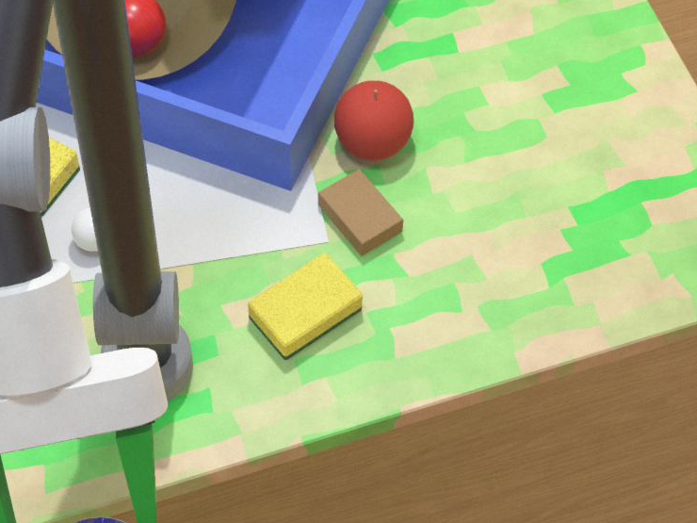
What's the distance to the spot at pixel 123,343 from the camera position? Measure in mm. 1248
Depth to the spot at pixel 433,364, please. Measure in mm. 1356
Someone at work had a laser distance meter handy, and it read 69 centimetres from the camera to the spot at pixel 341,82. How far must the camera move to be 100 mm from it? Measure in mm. 590
